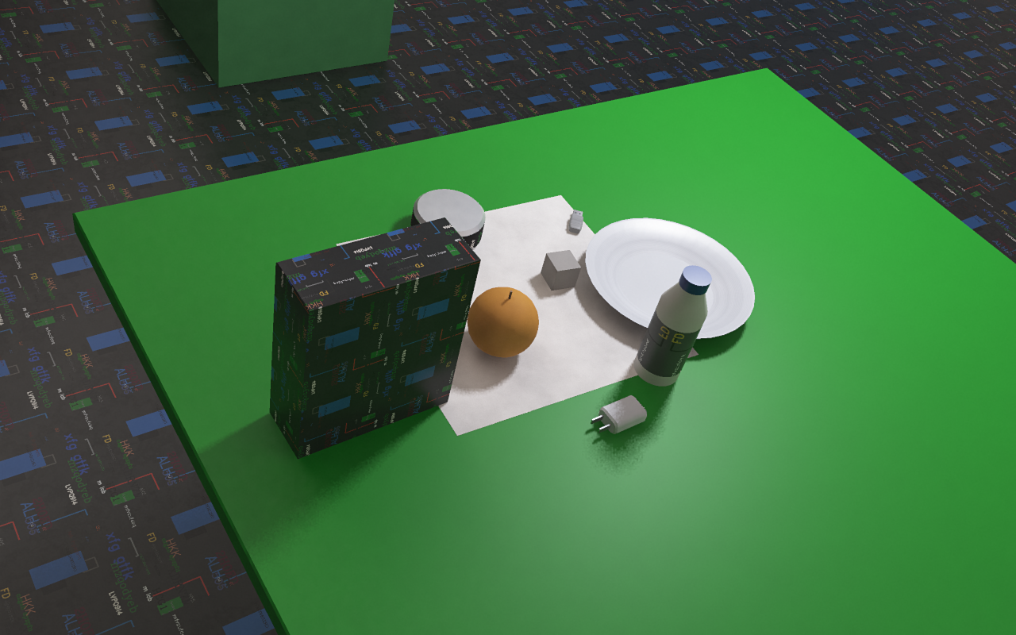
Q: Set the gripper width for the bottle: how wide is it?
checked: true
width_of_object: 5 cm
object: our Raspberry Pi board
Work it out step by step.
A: Distance ≈ 101.8 cm
Opposite edges: (653, 315), (697, 335)
Size in the image = √((697 - 653)² + (335 - 315)²) = 48 px
Focal length ≈ 990 px
Real size = distance · size in the image / focal length = 101.8 · 48 / 990 = 4.9 cm
